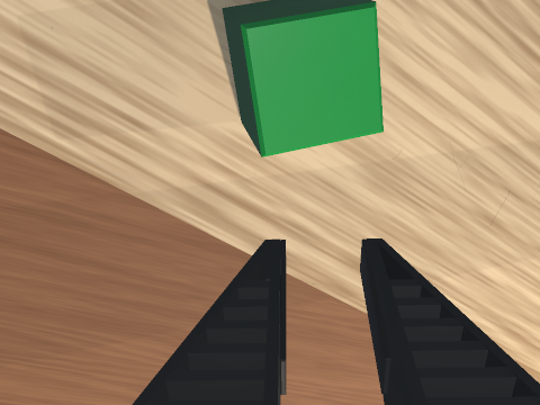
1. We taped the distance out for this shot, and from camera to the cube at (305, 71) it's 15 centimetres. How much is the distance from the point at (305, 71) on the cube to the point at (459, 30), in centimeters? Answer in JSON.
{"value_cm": 7}
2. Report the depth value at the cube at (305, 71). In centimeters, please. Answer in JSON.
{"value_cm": 15}
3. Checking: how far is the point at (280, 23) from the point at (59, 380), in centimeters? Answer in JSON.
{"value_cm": 15}
